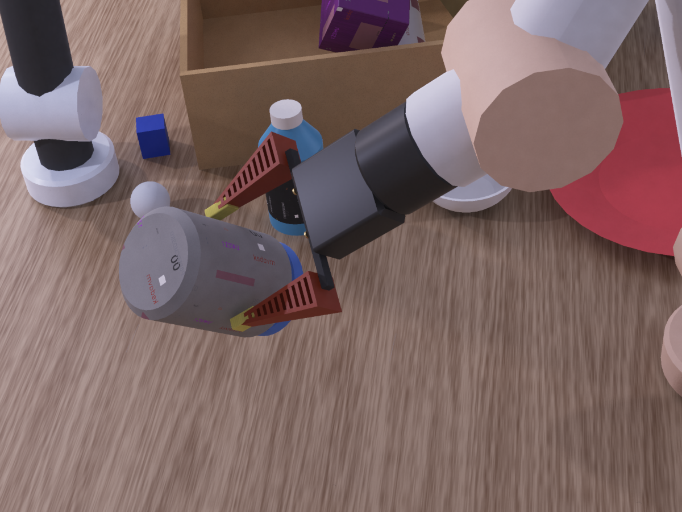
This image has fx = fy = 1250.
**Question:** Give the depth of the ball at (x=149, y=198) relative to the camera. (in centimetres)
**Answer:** 124

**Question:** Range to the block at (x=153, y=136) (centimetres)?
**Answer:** 132.7

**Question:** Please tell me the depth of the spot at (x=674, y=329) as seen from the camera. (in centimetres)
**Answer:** 105.3

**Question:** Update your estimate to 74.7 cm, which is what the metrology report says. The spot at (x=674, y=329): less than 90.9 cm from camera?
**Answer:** Yes.

